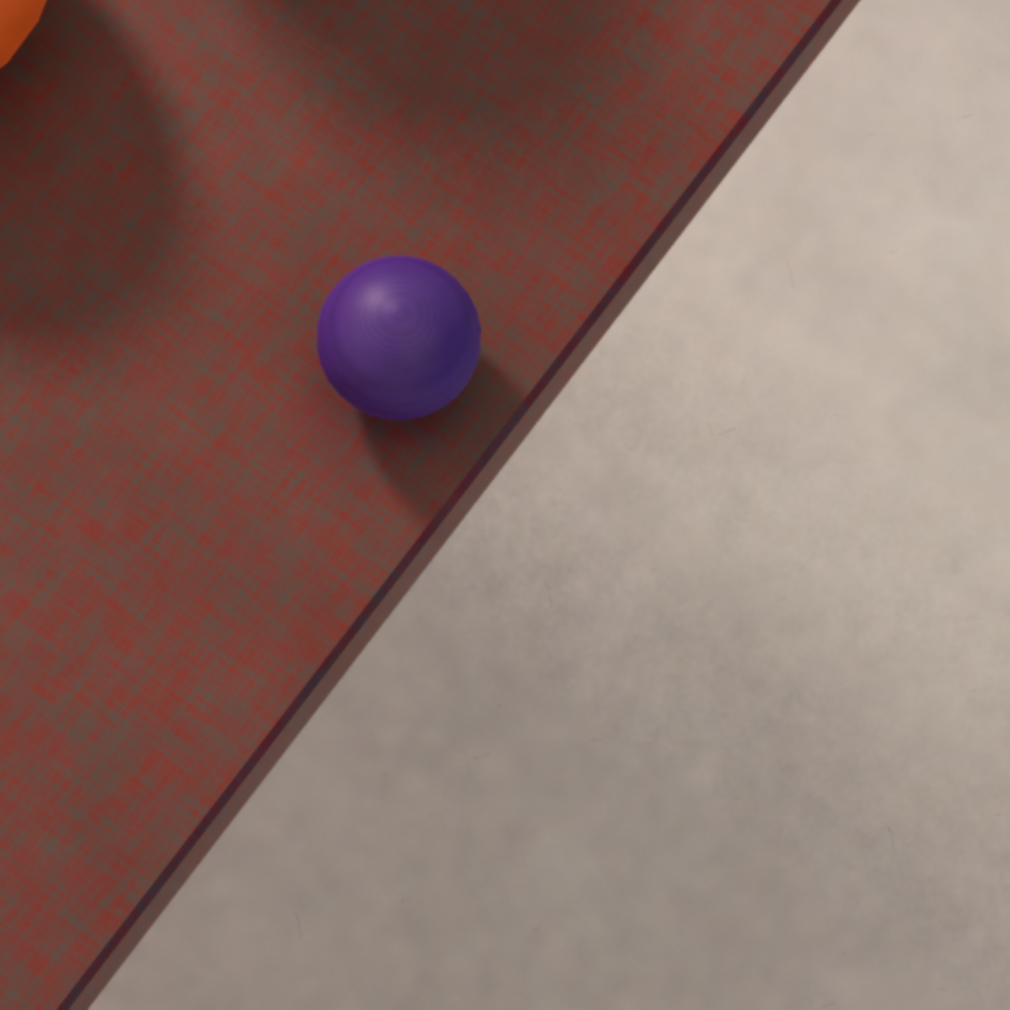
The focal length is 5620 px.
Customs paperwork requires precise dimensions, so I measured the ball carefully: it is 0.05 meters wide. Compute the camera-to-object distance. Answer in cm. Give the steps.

Physical size ≈ 5.0 cm (your figure)
Edges: (318, 337), (480, 337)
Apparent size = 480 − 318 = 162 px
Distance from the camera = focal length × physical size / apparent size = 5620 × 5.0 / 162 = 173.5 cm
